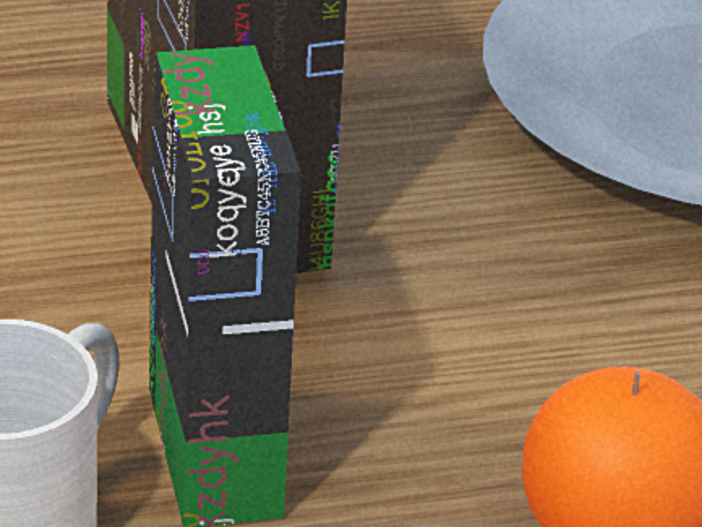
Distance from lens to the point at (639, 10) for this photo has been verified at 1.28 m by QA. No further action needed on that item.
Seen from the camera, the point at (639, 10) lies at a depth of 1.28 m.
